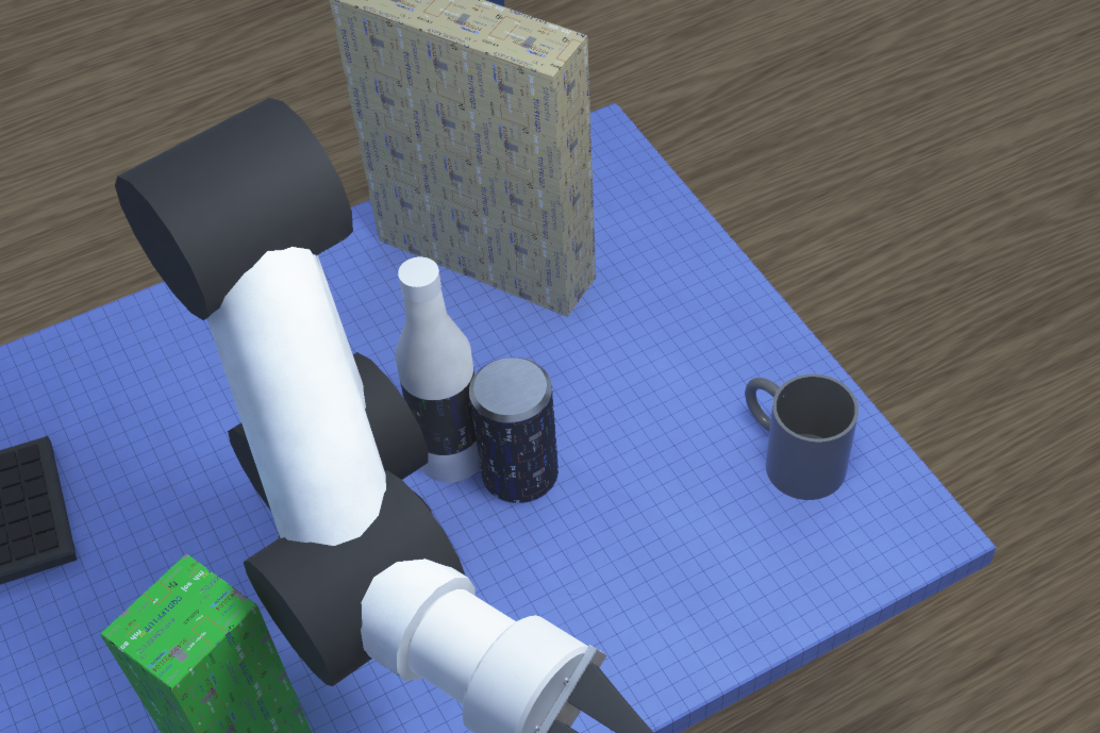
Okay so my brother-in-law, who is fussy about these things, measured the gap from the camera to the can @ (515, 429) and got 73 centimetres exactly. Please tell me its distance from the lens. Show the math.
Depth = 73.0 cm (given)
No estimate is needed, so the answer is 73.0 cm.
